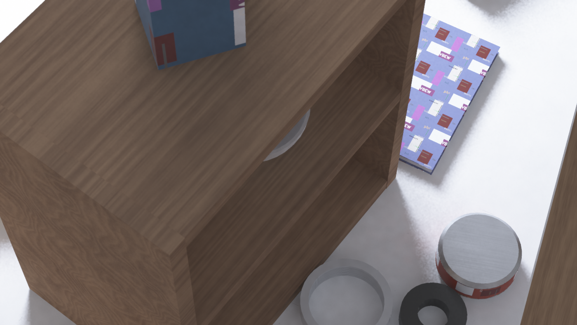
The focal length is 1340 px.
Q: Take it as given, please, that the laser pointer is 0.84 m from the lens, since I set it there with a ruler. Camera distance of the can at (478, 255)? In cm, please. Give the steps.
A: Physical span ≈ 8.4 cm
Opposite edges: (437, 245), (519, 266)
Span in the image = √((519 − 437)² + (266 − 245)²) = 85 px
Depth = focal length × physical span ÷ span in the image = 1340 × 8.4 ÷ 85 = 132.4 cm
